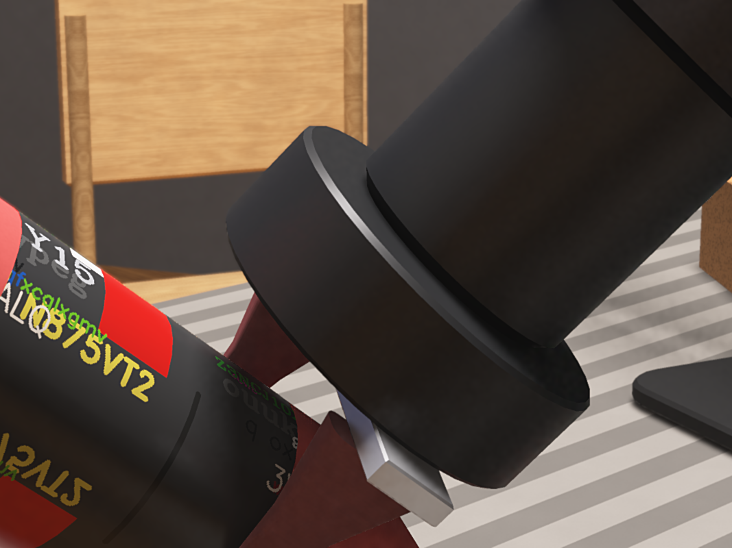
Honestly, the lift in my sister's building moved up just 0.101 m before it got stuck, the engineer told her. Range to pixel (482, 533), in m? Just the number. 0.722
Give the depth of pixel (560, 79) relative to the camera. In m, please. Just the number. 0.344
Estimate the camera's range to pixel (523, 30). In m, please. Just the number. 0.353
